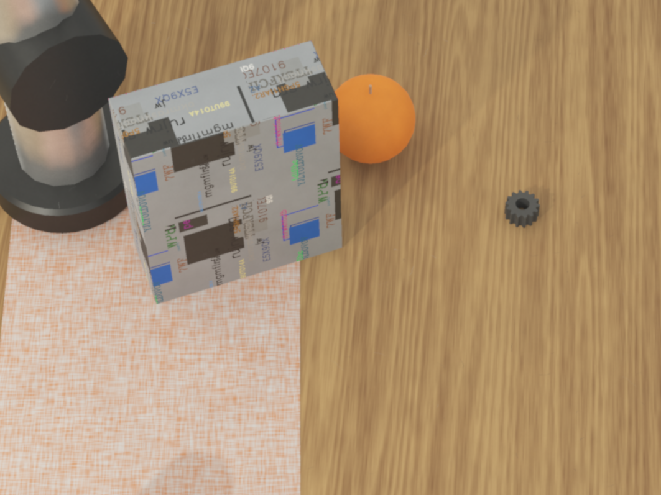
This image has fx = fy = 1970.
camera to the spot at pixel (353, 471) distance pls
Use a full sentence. The depth of the spot at pixel (353, 471) is 1.6m.
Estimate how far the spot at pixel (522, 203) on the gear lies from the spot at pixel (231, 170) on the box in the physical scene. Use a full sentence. Measured point to point, the spot at pixel (231, 170) on the box and the spot at pixel (522, 203) on the gear are 0.3m apart.
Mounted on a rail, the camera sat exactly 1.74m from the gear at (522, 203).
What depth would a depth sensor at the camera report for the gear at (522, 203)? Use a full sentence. The distance between the lens and the gear at (522, 203) is 1.74m.
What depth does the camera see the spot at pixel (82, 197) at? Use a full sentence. The spot at pixel (82, 197) is at a depth of 1.72m.
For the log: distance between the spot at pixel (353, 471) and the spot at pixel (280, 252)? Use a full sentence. The segment joining the spot at pixel (353, 471) and the spot at pixel (280, 252) has a length of 0.21m.
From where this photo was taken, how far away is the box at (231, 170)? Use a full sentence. The camera depth at the box at (231, 170) is 1.58m.
